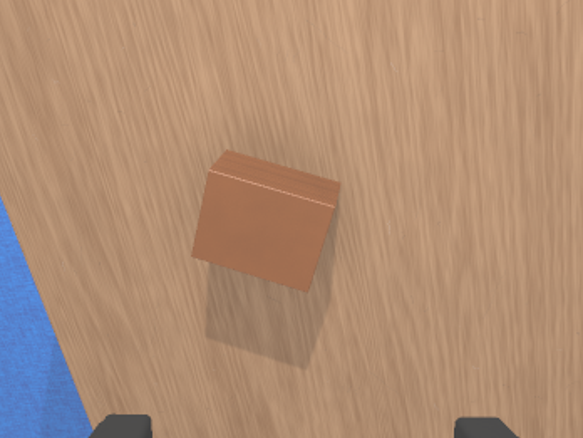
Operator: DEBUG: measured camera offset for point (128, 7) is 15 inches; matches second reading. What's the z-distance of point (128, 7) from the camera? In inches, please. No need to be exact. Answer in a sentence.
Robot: Point (128, 7) sits 15 inches from the camera.
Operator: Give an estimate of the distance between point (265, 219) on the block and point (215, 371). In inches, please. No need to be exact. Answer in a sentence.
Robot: The vector from point (265, 219) on the block to point (215, 371) has a length of 7 inches.
